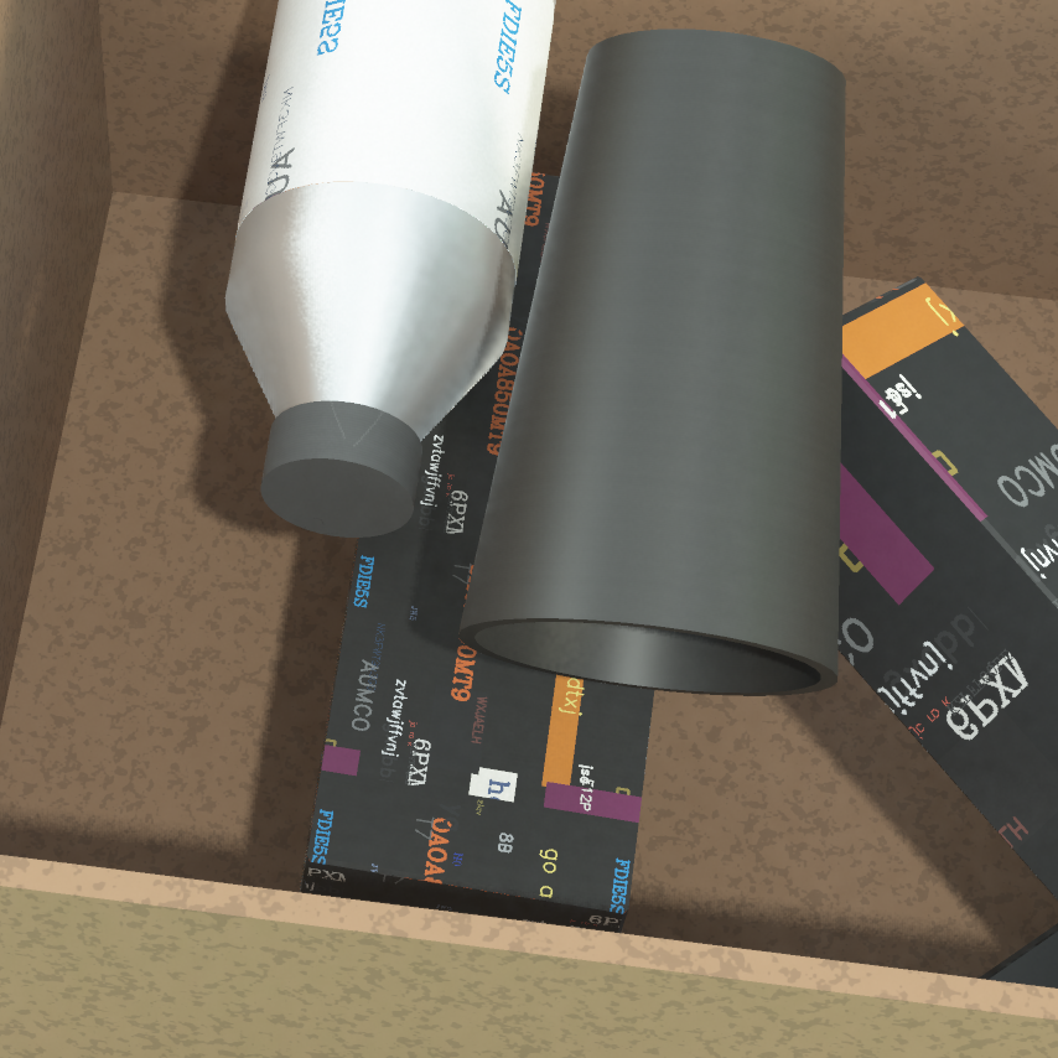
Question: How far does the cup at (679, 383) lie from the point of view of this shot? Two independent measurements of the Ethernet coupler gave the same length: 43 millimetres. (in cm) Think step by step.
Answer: Real size ≈ 12.4 cm
Endpoints: (646, 687), (679, 29)
Size in pixels = sqrt((679 - 646)^2 + (687 - 29)^2) = 659 px
Focal length ≈ 4310 px
Distance = focal length * real size / size in pixels = 4310 * 12.4 / 659 = 81.1 cm
